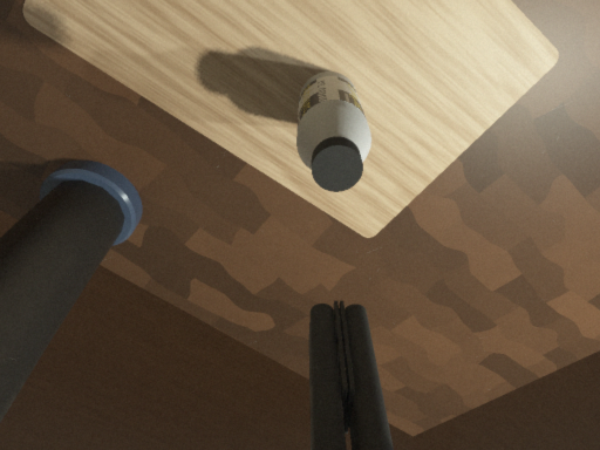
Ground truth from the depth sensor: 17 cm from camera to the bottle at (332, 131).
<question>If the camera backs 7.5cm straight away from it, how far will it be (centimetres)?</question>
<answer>24.5</answer>
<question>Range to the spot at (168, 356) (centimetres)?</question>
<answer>142.1</answer>
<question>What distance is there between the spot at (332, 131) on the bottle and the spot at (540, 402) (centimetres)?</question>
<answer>183.6</answer>
